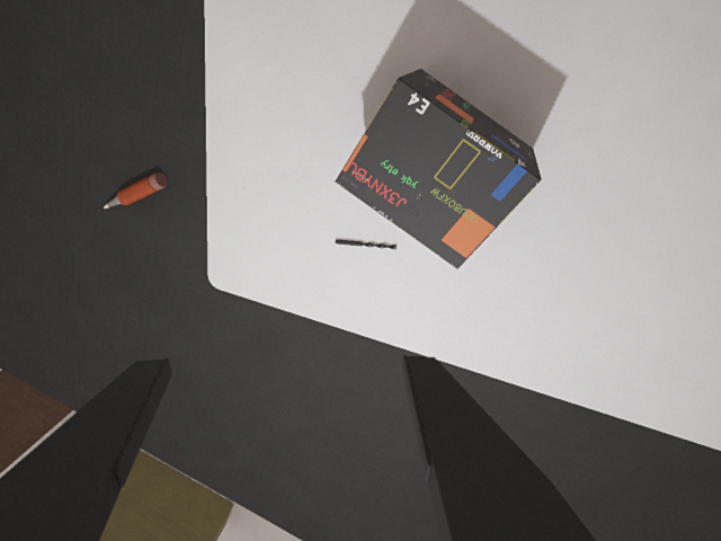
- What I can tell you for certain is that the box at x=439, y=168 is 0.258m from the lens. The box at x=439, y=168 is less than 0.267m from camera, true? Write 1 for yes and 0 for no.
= 1
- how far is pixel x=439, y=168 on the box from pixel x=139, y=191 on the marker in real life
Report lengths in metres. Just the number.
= 0.297
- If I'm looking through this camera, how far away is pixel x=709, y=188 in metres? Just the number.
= 0.3
